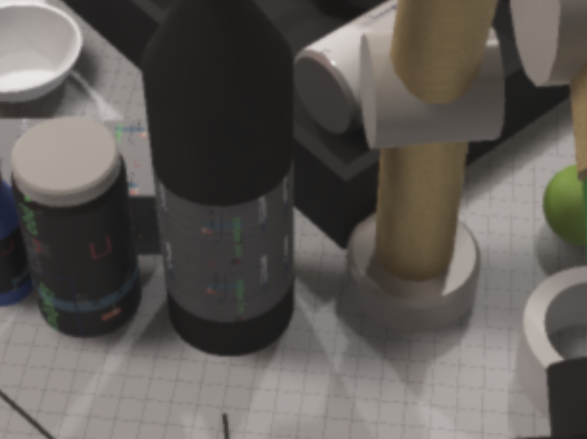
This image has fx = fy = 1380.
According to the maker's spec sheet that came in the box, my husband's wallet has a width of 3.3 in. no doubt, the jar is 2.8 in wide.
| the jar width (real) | 2.8 in |
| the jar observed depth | 34.9 in |
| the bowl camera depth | 46.5 in |
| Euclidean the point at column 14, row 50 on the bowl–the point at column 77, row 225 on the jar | 13.4 in |
